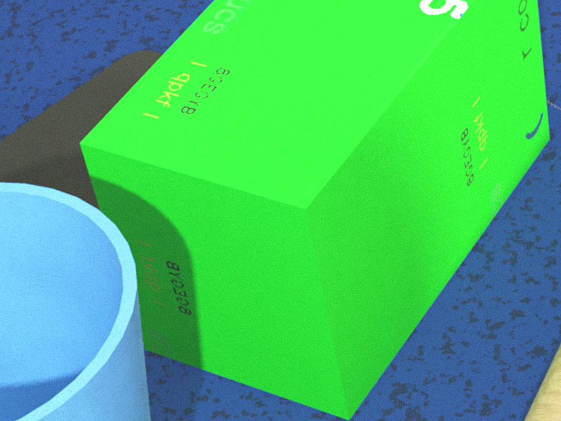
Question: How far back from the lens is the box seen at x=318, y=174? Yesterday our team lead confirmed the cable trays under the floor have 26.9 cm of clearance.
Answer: Depth: 47.7 cm.

